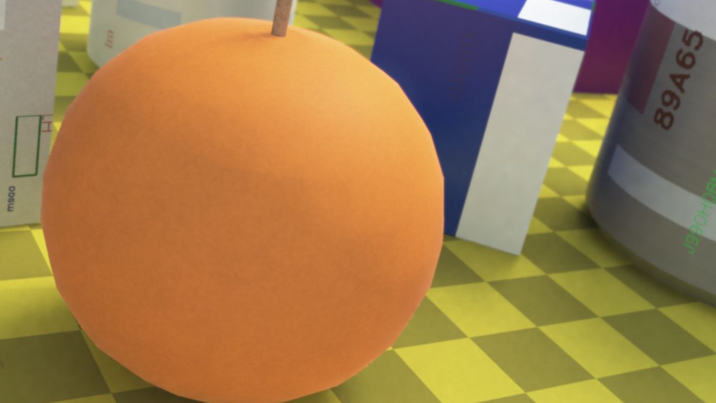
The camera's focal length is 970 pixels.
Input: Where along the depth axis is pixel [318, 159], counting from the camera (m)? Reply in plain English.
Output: That's 0.139 metres.
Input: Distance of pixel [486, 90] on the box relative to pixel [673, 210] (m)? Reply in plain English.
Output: They're about 0.056 metres apart.
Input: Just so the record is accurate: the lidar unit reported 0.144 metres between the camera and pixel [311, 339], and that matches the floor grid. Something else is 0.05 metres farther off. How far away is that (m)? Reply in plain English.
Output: Going by the figure you gave, it's 0.194 metres.
